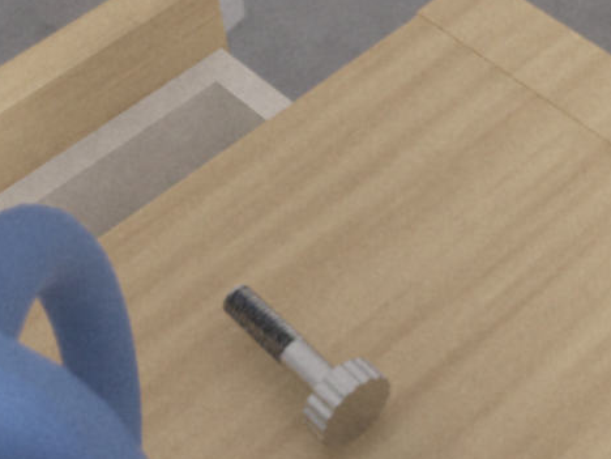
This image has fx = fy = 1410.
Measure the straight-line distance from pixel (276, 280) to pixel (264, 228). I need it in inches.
0.5
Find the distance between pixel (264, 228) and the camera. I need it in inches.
10.1
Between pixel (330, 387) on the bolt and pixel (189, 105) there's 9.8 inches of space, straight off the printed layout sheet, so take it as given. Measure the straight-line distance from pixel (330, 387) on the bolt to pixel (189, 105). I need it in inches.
9.8
